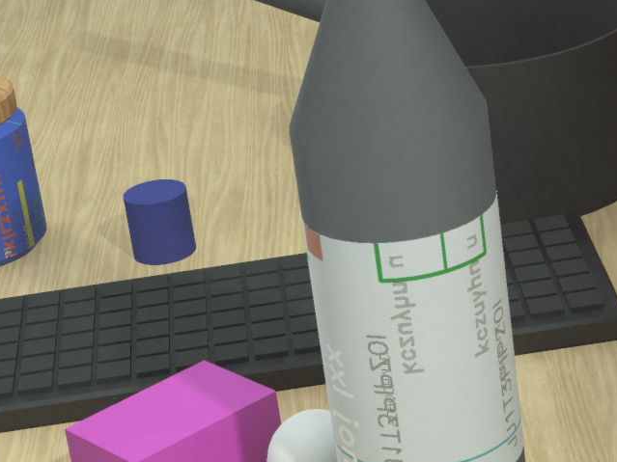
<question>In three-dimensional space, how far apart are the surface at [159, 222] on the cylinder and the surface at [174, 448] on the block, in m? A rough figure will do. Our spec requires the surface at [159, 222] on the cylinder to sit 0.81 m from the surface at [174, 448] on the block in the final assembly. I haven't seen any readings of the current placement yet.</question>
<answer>0.28</answer>
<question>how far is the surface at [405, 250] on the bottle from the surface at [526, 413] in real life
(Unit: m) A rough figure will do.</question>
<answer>0.2</answer>
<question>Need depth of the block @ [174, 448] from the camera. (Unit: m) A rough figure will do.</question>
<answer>0.95</answer>
